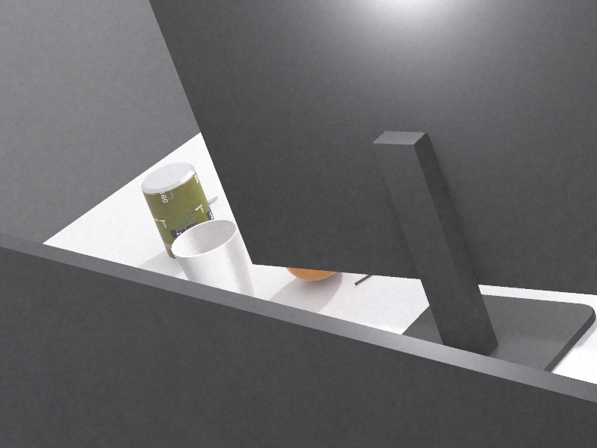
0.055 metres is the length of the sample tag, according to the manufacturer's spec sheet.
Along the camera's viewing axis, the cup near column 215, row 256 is 2.61 metres out.
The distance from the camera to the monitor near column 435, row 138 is 2.27 metres.
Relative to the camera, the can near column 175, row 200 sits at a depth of 2.8 metres.
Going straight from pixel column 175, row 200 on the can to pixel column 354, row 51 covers 0.59 metres.
